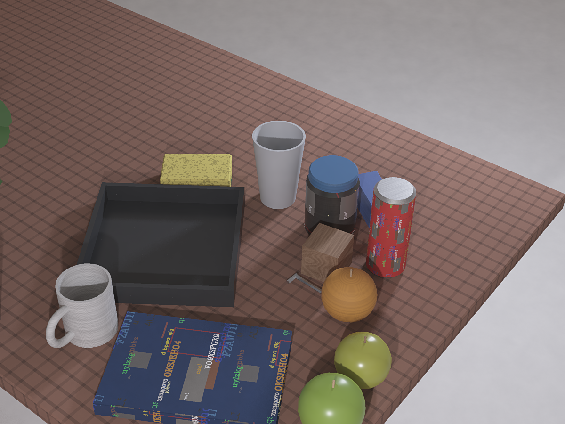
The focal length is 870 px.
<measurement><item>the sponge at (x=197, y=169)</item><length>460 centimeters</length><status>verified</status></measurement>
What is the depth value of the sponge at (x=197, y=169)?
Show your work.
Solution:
460 centimeters can't be right, so I'll go by the picture.
Actual size ≈ 10.2 cm
Opposite edges: (161, 169), (231, 170)
Apparent size = √((231 − 161)² + (170 − 169)²) = 70 px
Distance from the camera = focal length × actual size / apparent size = 870 × 10.2 / 70 = 126.8 cm
